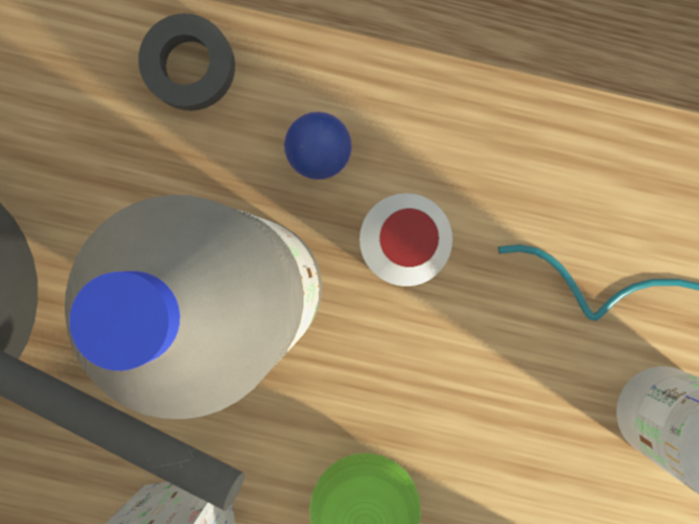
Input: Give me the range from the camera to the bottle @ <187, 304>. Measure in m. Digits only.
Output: 0.291
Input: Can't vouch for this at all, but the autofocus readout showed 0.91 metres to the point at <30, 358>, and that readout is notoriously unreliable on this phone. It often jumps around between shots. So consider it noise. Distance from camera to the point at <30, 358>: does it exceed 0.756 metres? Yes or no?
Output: No
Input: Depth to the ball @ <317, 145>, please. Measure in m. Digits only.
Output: 0.534
